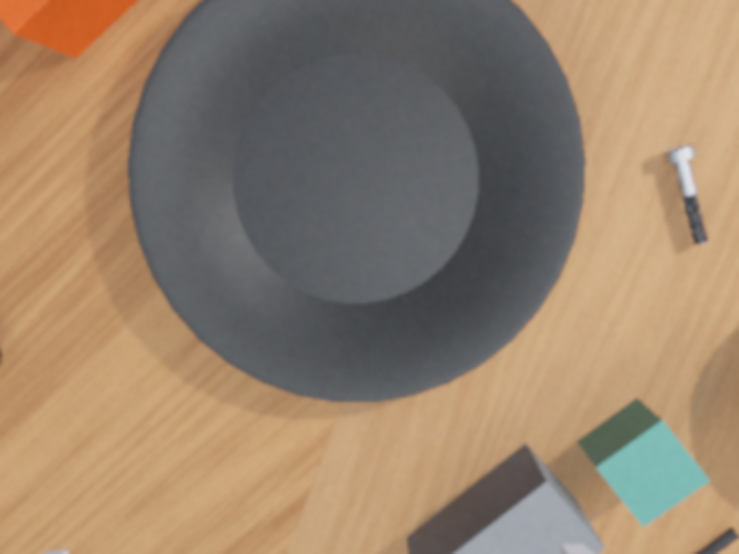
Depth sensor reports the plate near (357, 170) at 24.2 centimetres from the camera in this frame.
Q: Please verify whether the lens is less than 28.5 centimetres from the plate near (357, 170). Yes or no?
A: yes
